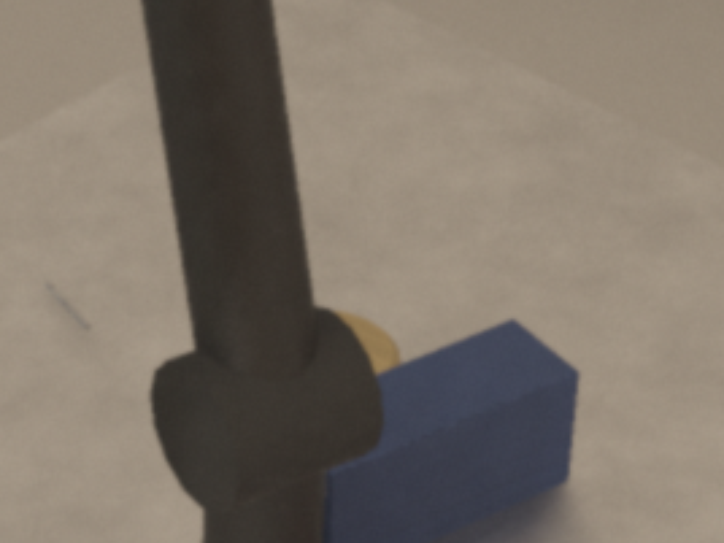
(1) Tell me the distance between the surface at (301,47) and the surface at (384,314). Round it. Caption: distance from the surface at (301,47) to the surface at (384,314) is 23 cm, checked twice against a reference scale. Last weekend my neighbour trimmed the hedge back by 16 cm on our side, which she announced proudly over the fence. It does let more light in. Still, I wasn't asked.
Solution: 23 cm.
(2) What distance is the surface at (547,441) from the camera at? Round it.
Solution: 153 cm.
